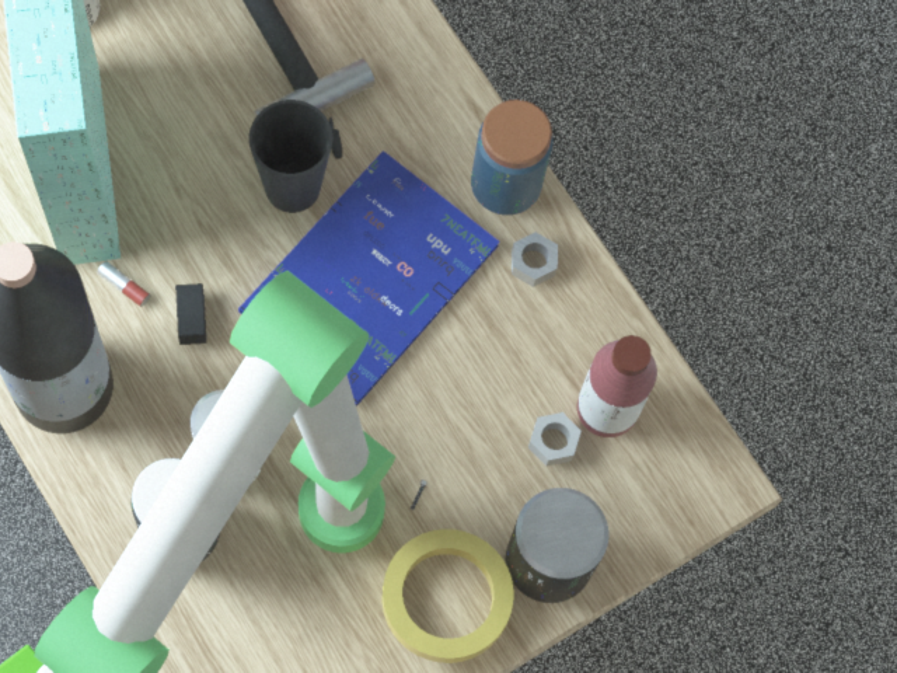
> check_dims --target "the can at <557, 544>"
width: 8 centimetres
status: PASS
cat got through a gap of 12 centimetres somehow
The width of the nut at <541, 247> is 4 centimetres.
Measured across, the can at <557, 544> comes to 8 centimetres.
